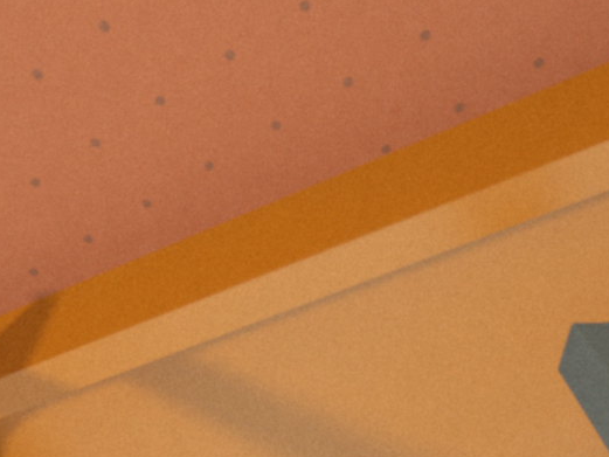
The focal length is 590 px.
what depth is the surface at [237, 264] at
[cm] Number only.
9.8
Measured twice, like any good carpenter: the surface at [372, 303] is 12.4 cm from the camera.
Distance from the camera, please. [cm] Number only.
12.4
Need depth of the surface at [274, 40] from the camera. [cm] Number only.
9.9
